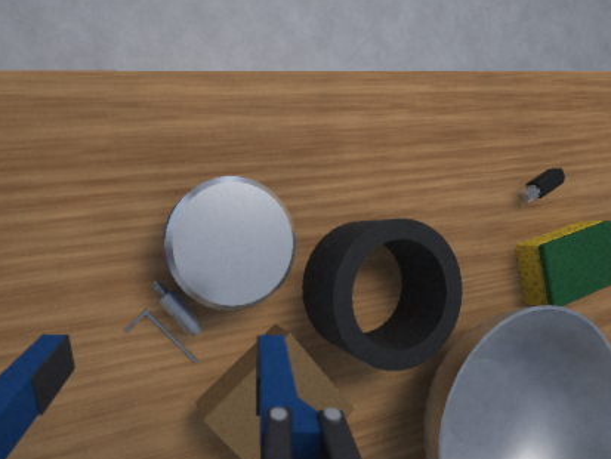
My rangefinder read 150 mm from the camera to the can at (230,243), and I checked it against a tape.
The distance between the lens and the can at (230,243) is 150 mm.
